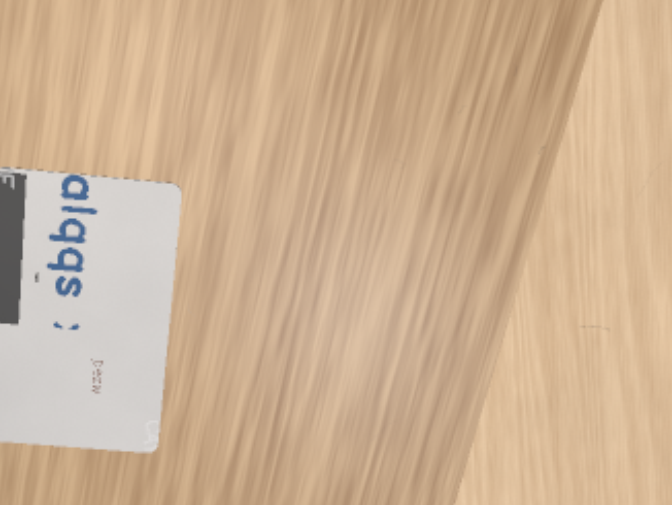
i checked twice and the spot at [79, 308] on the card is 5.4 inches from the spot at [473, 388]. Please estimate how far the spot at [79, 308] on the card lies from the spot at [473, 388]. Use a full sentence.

The segment joining the spot at [79, 308] on the card and the spot at [473, 388] has a length of 5.4 inches.

